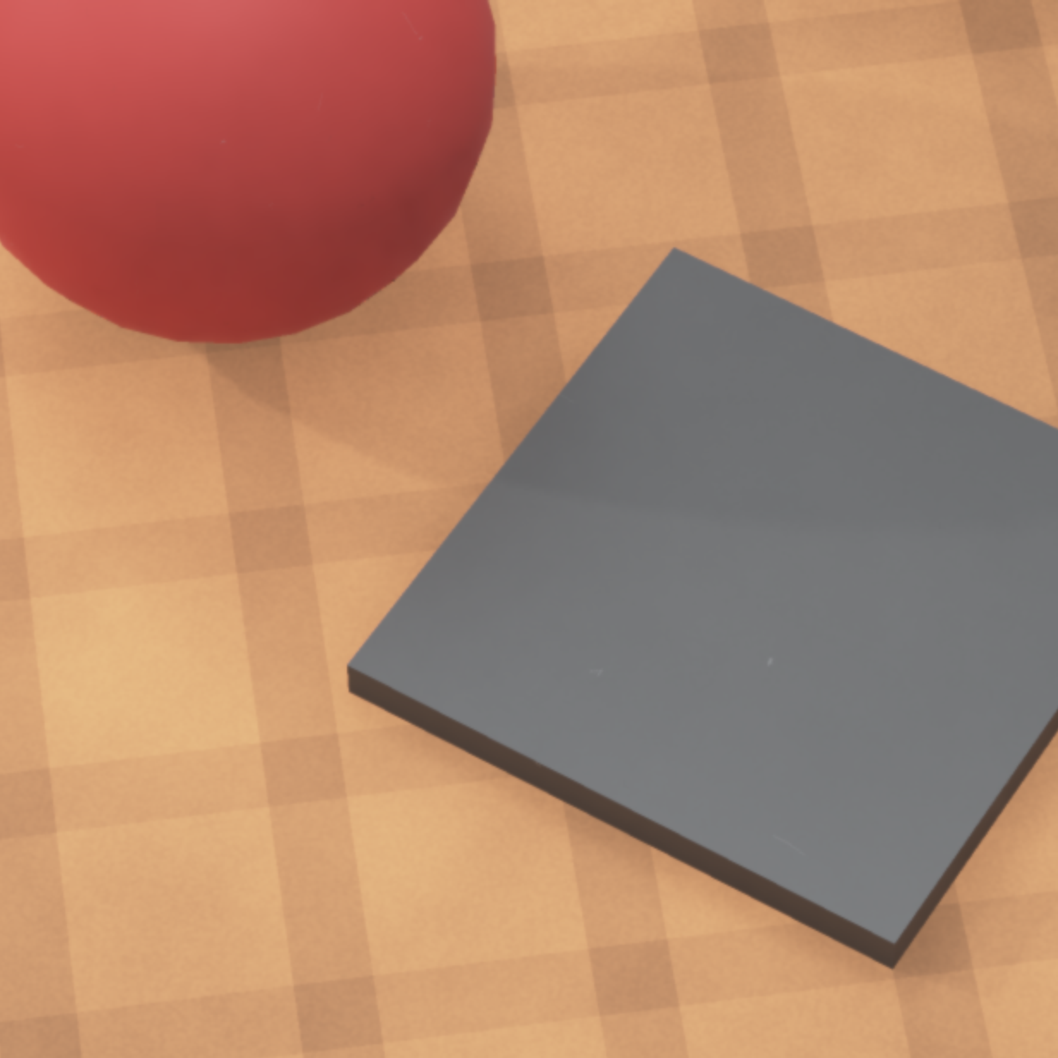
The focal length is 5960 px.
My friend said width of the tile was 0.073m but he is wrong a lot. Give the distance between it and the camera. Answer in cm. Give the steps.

Actual size ≈ 8.4 cm
Edge pixels: (508, 458), (1053, 736)
Size in the image = √((1053 − 508)² + (736 − 458)²) = 612 px
Depth = focal length × actual size / size in the image = 5960 × 8.4 / 612 = 81.8 cm
